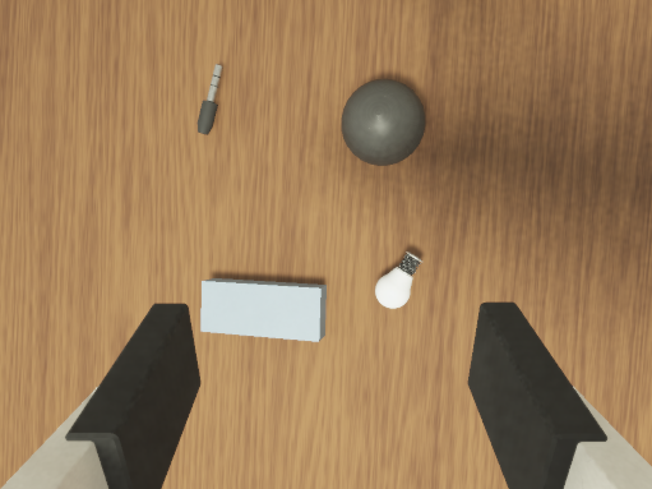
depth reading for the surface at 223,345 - 366 mm
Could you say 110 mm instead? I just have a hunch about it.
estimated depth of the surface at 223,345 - 366 mm
